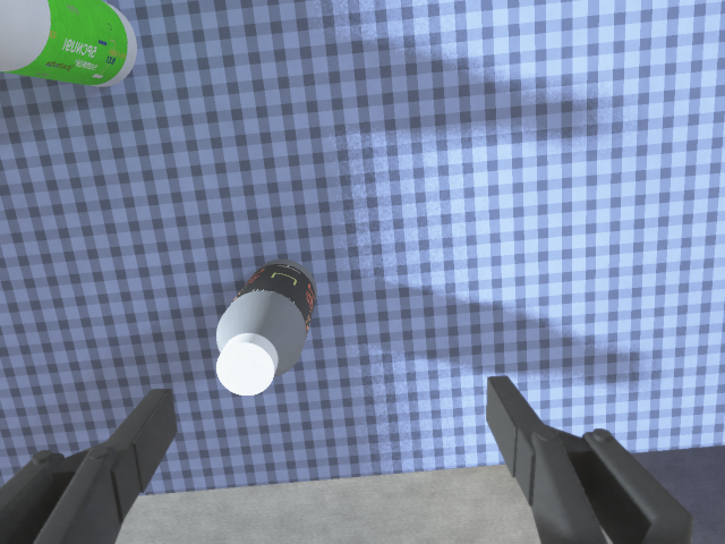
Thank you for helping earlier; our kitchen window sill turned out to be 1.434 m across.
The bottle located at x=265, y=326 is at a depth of 0.294 m.
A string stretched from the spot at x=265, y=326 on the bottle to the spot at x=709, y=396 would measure 0.366 m.
